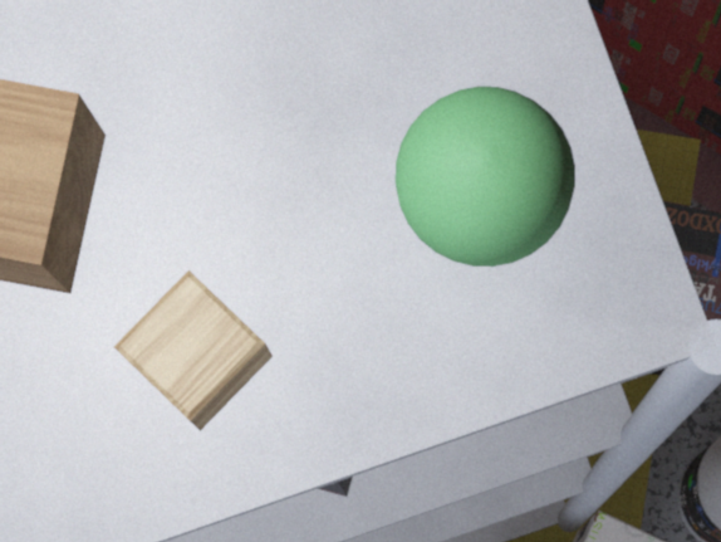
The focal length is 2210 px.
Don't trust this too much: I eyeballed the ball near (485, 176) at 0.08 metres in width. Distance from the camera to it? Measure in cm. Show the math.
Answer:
Physical span ~ 4.2 cm
Opposite edges: (396, 176), (574, 176)
Span in the image = 574 - 396 = 178 px
Depth = focal length * physical span / span in the image = 2210 * 4.2 / 178 = 52.1 cm
